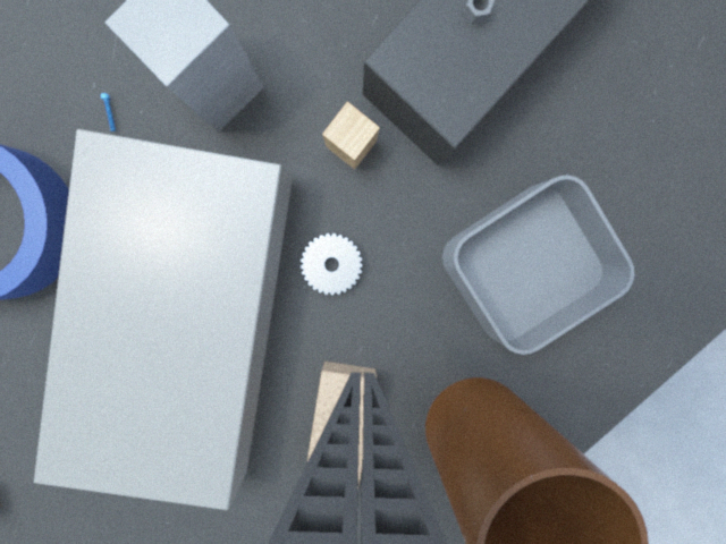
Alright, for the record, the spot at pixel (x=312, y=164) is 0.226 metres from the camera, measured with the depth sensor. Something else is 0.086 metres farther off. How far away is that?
It works out to 0.312 metres.

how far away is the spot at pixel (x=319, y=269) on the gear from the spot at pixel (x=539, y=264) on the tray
Straight line: 0.149 metres.

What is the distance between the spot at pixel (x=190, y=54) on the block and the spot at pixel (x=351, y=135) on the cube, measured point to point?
It comes to 0.088 metres.

